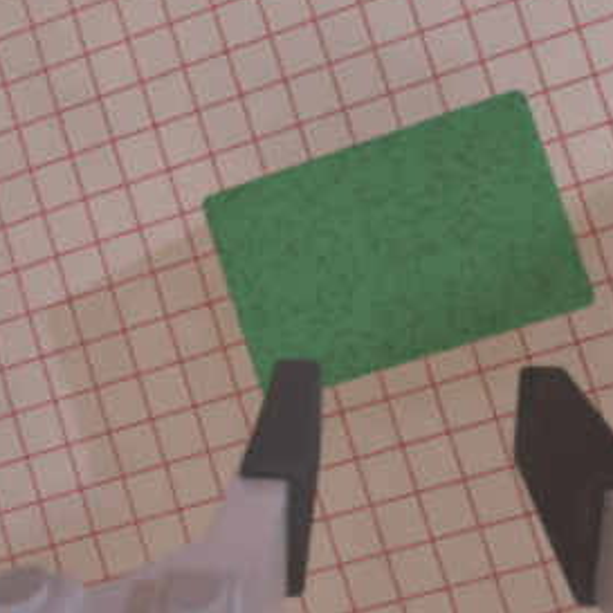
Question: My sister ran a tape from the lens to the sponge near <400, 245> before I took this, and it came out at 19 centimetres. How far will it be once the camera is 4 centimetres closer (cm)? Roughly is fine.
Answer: 15 centimetres.

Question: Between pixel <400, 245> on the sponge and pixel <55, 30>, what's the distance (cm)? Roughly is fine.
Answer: 18 centimetres.

